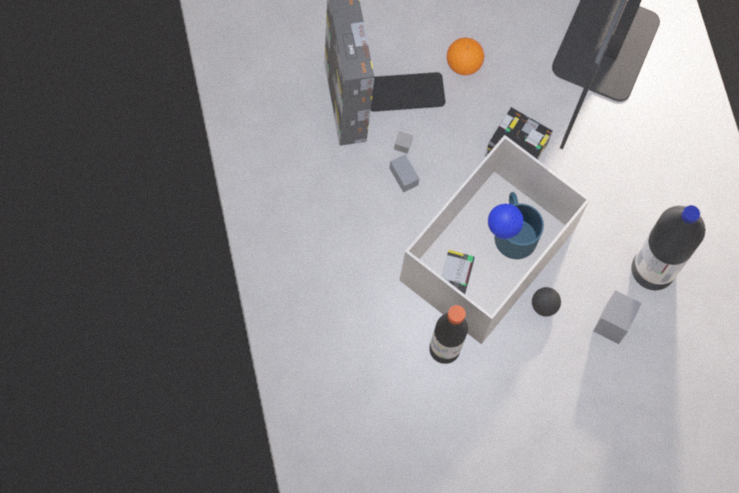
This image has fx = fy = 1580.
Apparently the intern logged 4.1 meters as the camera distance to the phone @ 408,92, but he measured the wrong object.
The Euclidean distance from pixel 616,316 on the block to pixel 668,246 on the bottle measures 0.2 meters.
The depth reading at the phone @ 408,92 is 3.2 meters.
